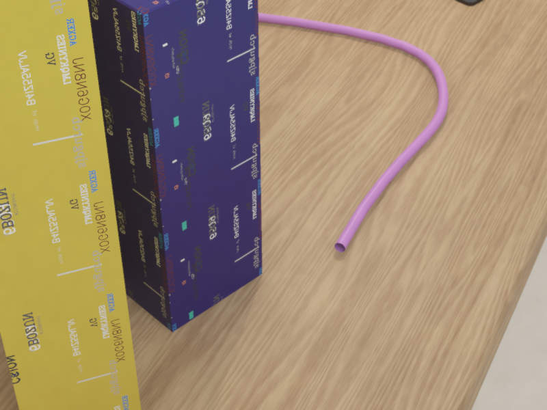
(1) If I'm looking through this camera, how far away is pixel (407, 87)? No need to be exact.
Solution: 30 inches
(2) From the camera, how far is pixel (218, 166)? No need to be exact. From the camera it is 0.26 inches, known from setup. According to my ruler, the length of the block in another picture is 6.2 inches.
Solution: It looks closer to 21 inches, so I'd double-check that 0.26 inches.
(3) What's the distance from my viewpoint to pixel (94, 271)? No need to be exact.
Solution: 17 inches
